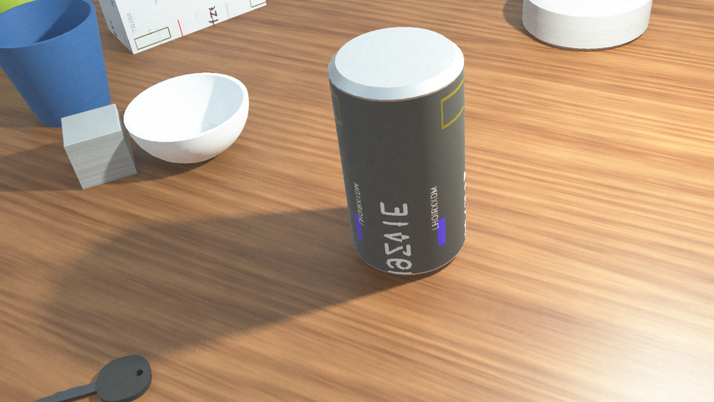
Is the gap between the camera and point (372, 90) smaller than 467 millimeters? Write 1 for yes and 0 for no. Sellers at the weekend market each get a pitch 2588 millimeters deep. 1
